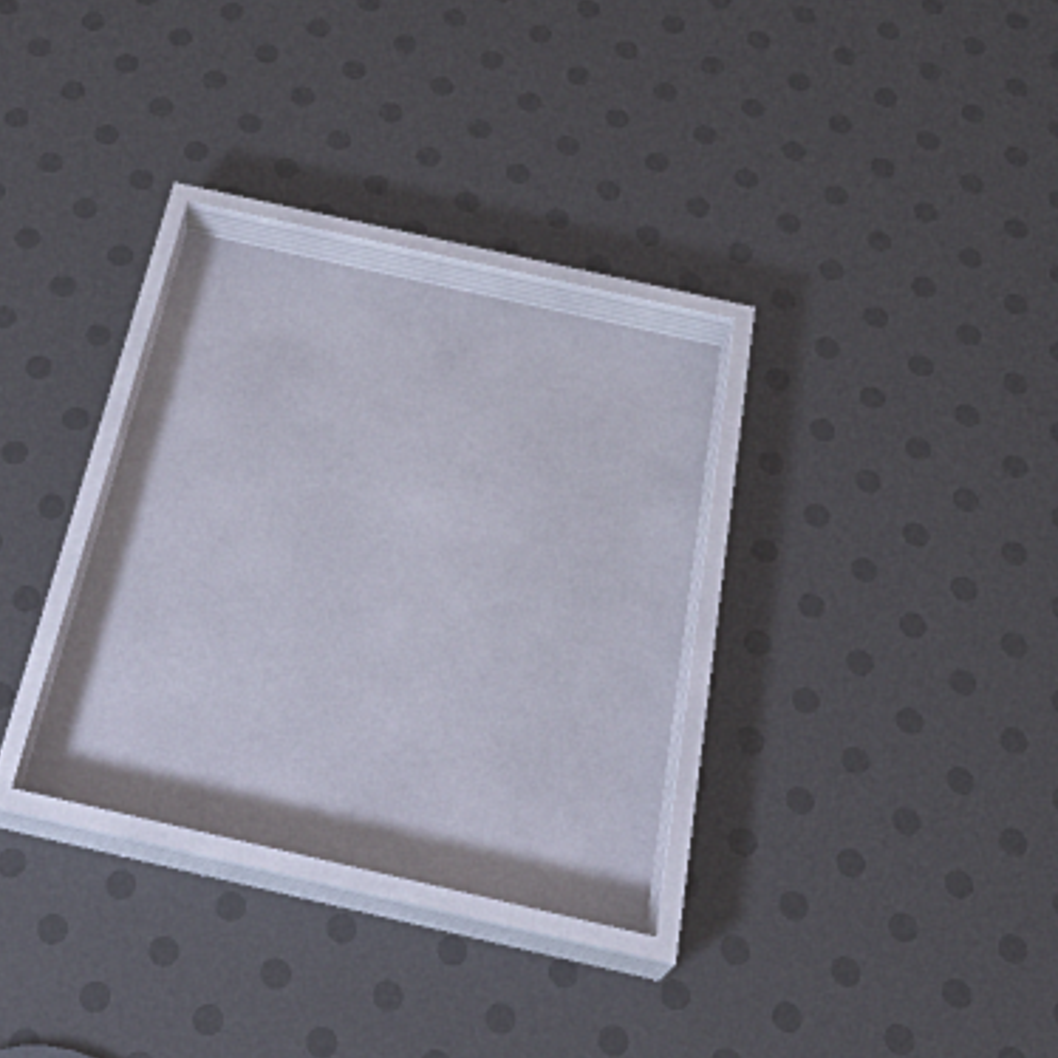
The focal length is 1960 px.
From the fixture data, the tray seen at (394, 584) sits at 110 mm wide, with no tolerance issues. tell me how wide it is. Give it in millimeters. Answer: 110 millimeters
